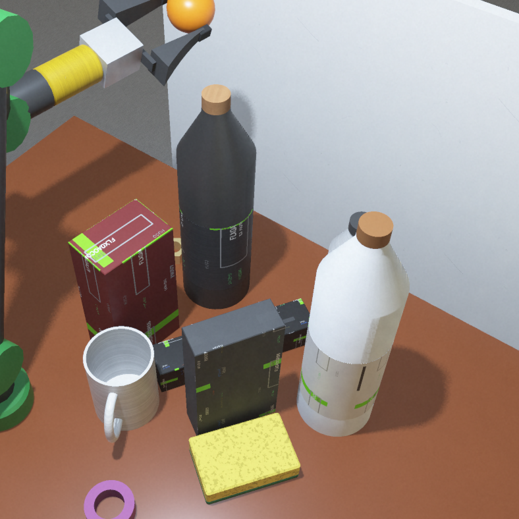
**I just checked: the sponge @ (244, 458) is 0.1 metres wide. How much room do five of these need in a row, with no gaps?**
0.5 metres.

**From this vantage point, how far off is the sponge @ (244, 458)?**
1.128 metres.

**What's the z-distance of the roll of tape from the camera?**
1.114 metres.

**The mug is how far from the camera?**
1.236 metres.

